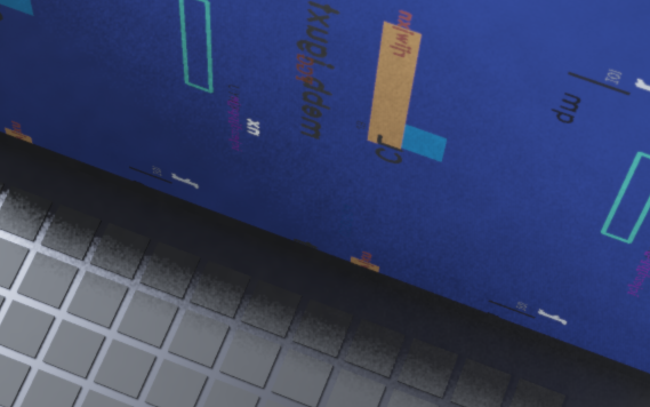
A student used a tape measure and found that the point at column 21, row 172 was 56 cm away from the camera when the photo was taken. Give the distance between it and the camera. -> 56 cm
